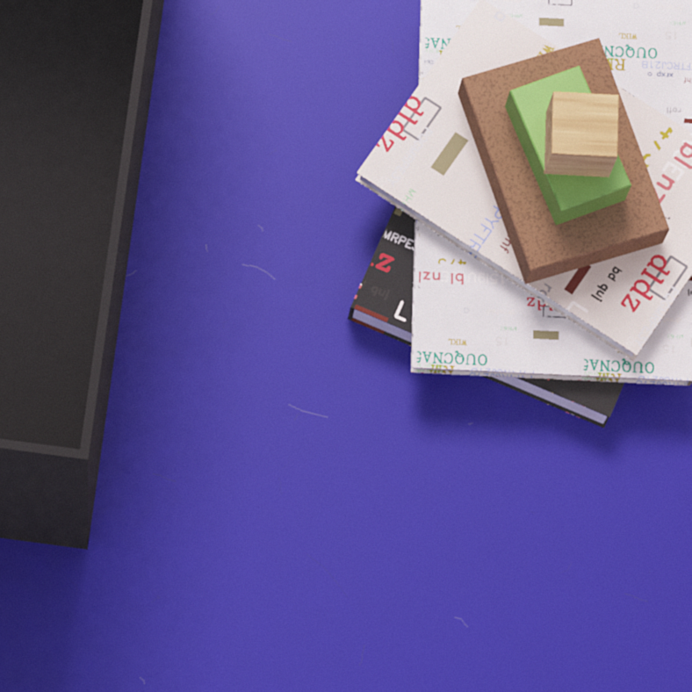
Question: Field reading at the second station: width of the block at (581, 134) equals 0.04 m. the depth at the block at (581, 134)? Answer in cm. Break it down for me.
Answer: Real size = 4.0 cm (your figure)
Edge pixels: (545, 132), (617, 136)
Apparent size = √((617 − 545)² + (136 − 132)²) = 72 px
Focal length ≈ 3800 px
Depth = focal length × real size ÷ apparent size = 3800 × 4.0 ÷ 72 = 211.1 cm
